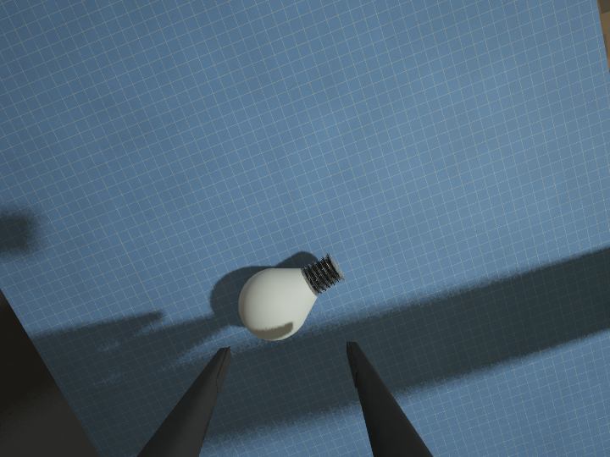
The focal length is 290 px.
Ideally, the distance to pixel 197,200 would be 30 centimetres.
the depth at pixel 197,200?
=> 24.5 centimetres
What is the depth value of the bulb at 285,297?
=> 20.8 centimetres
